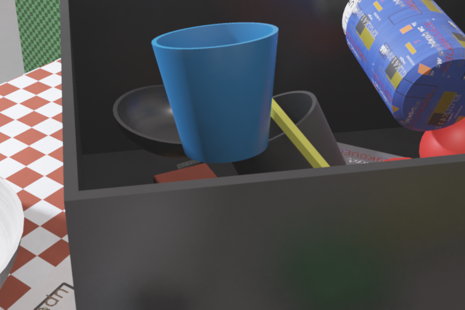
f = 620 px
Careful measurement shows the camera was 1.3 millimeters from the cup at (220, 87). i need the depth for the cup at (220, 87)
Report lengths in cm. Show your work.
1.3 millimeters can't be right, so I'll go by the picture.
Actual size ≈ 6.5 cm
Opposite edges: (168, 98), (272, 88)
Size in the image = √((272 - 168)² + (98 - 88)²) = 104 px
Distance = focal length × actual size / size in the image = 620 × 6.5 / 104 = 38.8 cm
